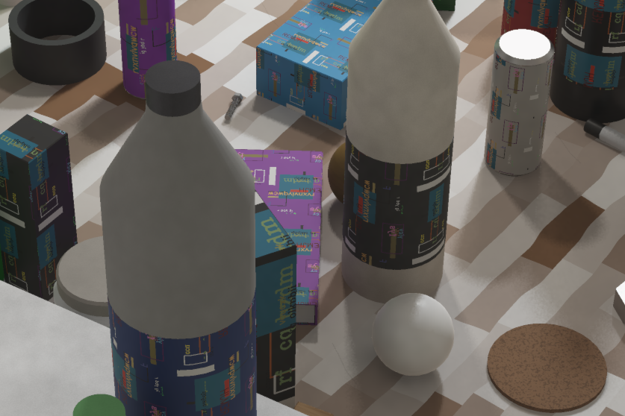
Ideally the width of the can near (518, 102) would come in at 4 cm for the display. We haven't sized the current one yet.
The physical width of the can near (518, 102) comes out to 5 cm.
